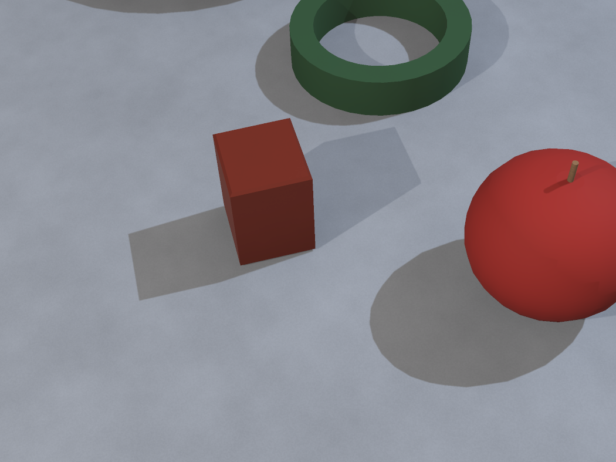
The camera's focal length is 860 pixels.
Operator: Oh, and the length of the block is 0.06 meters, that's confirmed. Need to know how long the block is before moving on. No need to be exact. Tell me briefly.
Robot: Based on your figure, 0.06 meters.
